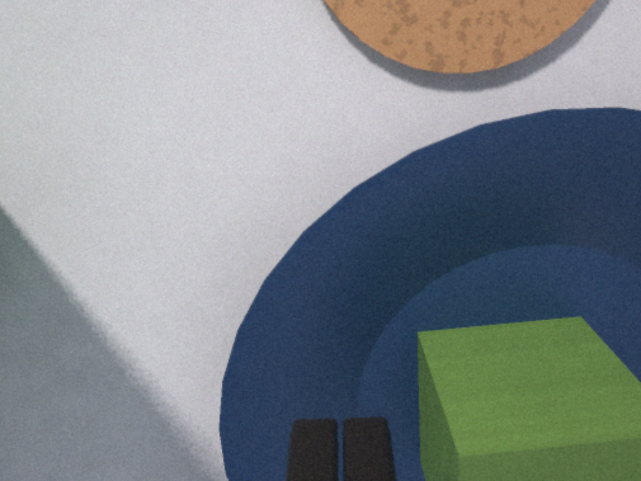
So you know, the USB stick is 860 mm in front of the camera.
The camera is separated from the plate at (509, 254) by 166 mm.
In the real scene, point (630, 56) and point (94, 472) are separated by 223 mm, point to point.
